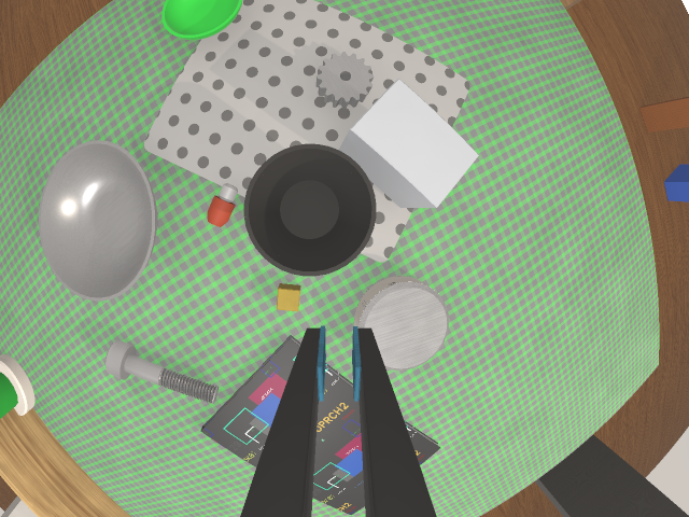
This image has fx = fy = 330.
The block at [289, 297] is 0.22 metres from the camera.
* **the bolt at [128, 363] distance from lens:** 0.21 metres.
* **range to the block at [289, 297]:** 0.22 metres.
